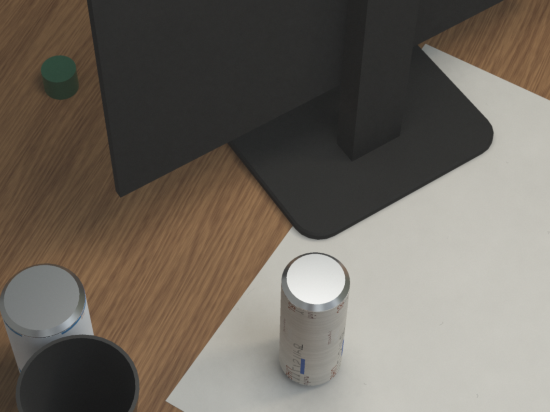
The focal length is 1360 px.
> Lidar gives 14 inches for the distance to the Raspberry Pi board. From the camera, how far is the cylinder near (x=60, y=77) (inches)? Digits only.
50.8
